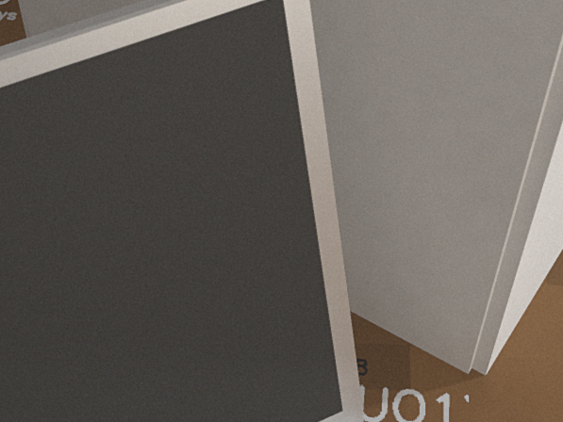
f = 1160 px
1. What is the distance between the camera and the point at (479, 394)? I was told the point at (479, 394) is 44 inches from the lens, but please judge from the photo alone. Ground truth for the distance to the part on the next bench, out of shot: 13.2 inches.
Estimated at 19.7 inches.
